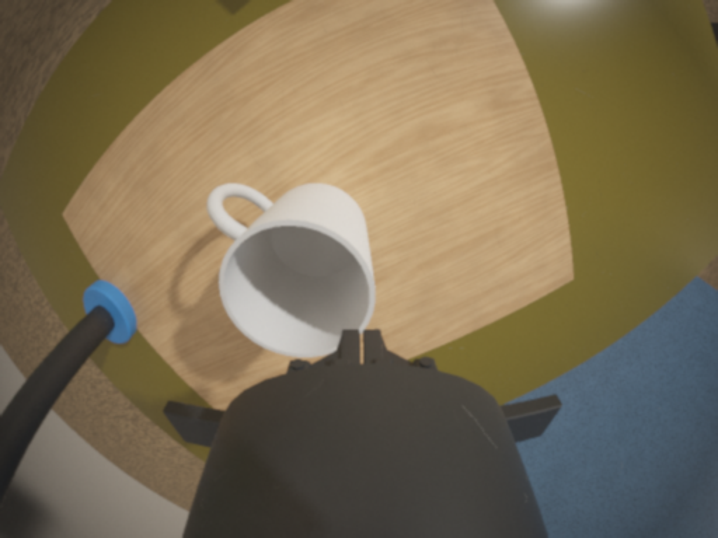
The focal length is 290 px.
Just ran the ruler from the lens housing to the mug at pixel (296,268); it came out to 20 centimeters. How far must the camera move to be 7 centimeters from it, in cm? 13
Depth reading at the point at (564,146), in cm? 16.4
